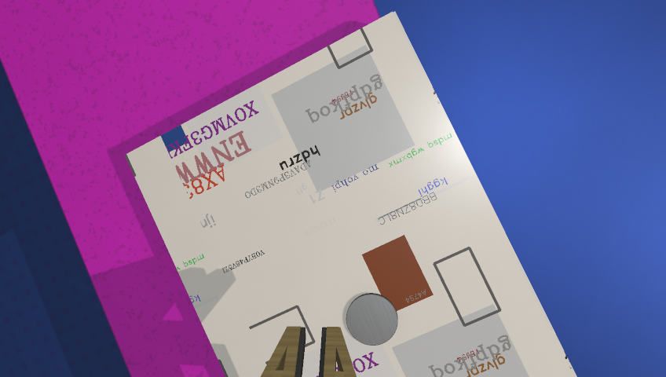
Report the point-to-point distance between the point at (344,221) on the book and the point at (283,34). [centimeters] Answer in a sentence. It comes to 8.8 cm.
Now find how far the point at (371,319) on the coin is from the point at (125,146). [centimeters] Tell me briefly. Around 13.6 cm.
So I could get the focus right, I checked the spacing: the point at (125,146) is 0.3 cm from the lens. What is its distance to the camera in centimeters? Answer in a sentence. That 0.3 cm doesn't fit this picture. I'd estimate 22.6 cm.
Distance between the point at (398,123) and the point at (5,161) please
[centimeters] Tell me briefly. Somewhere around 113.4 cm.
